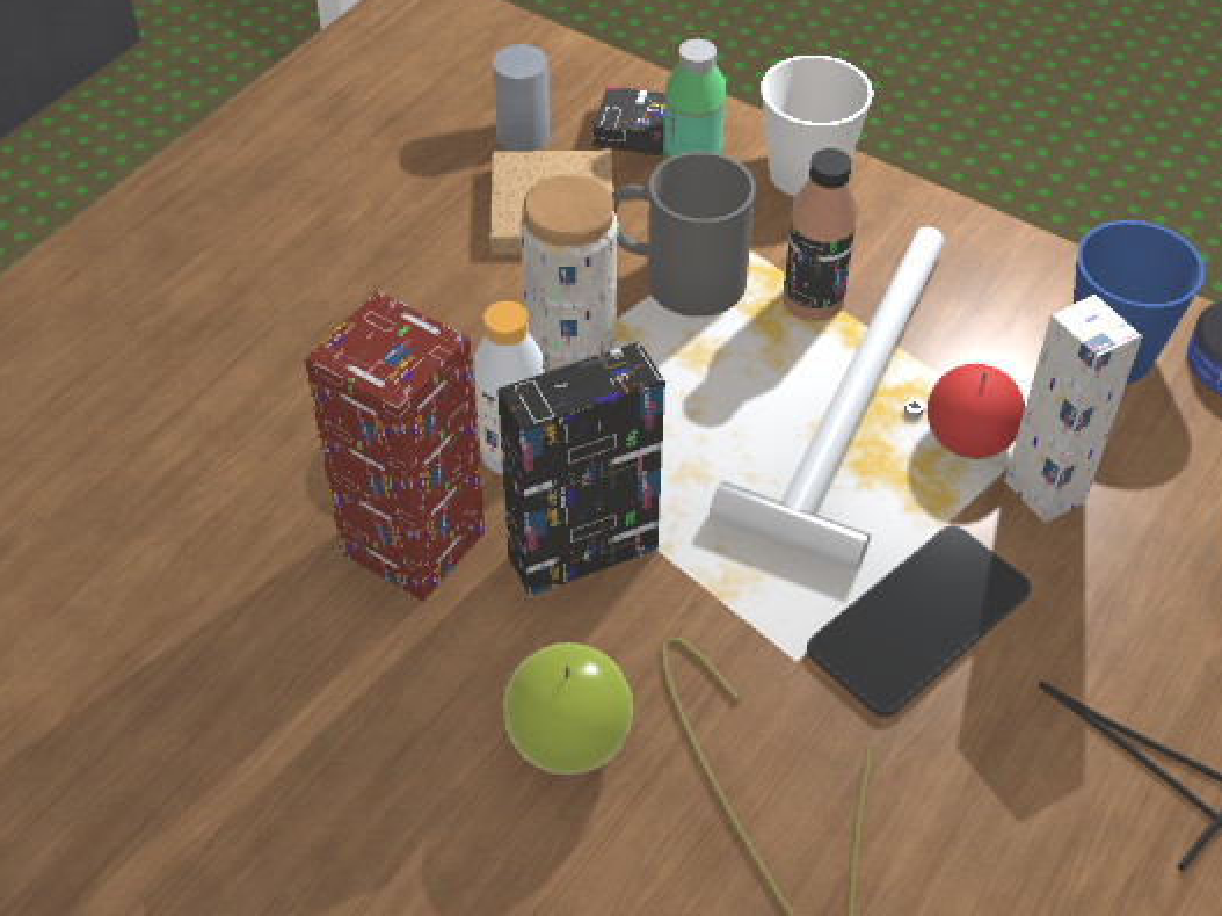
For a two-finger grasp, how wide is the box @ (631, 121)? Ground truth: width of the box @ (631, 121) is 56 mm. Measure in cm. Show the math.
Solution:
Real size = 5.6 cm, as given
So the width is 5.6 cm.
